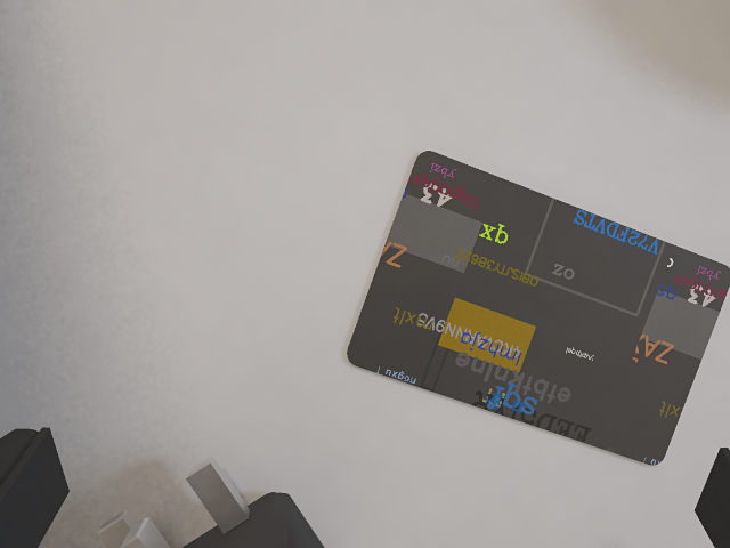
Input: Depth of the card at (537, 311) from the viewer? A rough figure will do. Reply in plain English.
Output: That's 15 cm.
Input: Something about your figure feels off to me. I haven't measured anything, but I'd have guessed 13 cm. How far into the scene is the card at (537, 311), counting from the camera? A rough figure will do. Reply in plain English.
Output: It's about 15 cm away.
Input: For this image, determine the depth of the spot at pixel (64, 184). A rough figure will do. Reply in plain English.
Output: 13 cm, roughly.
